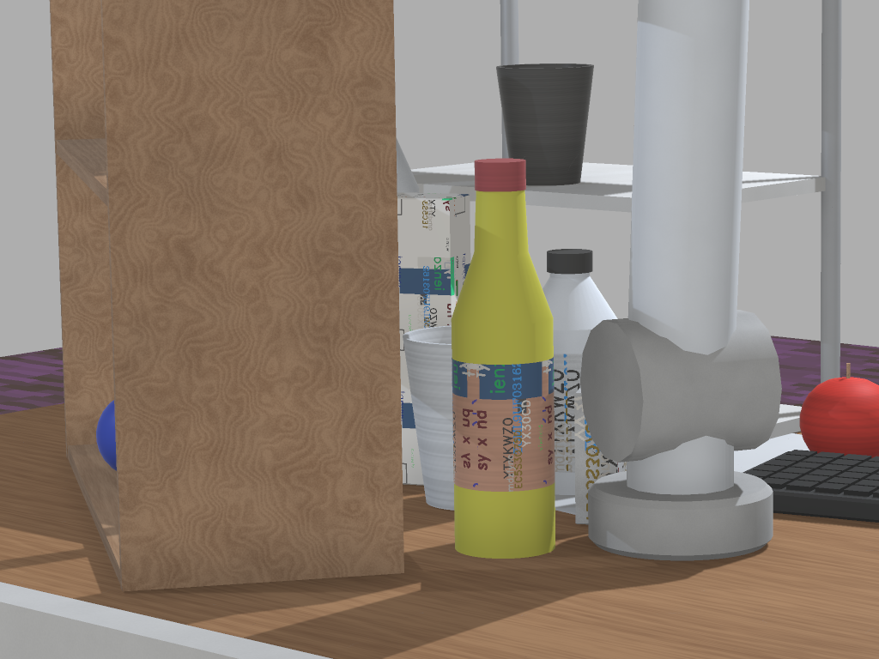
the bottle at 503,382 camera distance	158 centimeters
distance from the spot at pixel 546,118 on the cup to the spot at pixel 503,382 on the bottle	39 centimeters
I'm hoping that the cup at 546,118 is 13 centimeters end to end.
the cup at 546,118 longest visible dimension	9 centimeters
